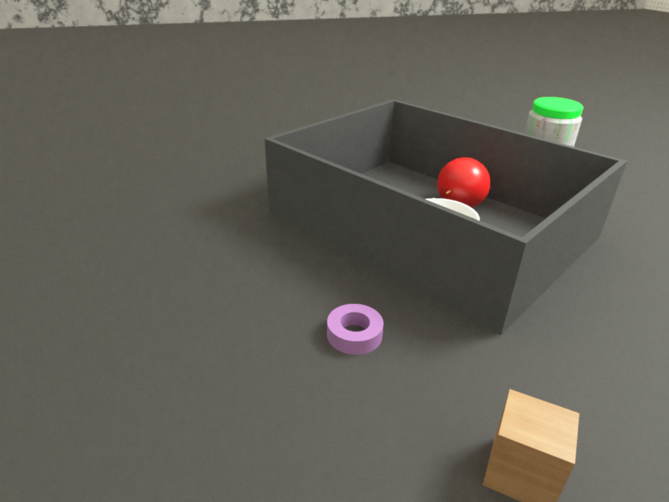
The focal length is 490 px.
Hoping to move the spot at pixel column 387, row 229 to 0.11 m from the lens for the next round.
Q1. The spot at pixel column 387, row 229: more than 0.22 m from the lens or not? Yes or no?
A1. Yes.

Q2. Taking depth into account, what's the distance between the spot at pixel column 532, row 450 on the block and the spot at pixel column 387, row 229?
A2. About 0.31 m apart.

